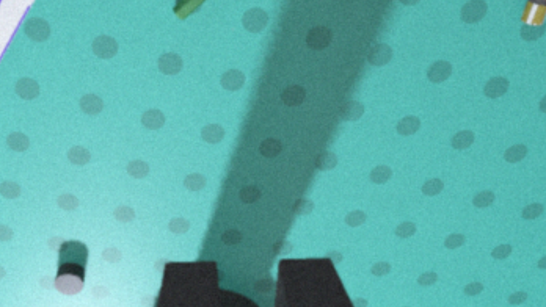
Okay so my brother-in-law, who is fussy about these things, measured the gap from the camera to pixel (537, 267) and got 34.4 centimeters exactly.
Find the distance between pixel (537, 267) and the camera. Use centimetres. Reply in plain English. I'll go with the given 34.4cm.
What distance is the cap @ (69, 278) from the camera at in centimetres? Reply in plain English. The depth is 29.2cm.
